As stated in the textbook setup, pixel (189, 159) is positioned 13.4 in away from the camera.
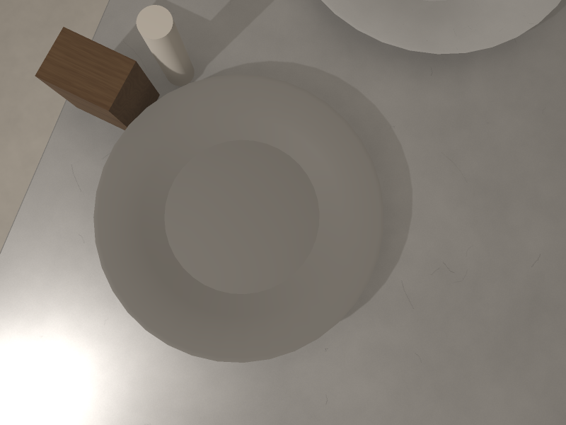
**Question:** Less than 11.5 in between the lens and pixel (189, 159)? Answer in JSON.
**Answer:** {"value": false}

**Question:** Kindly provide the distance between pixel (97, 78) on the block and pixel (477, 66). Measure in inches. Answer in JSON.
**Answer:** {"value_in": 13}

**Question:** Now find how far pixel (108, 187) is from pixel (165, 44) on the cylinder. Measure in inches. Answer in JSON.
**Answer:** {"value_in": 4.8}

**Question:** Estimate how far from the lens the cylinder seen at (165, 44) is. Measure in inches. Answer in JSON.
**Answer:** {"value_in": 11.2}

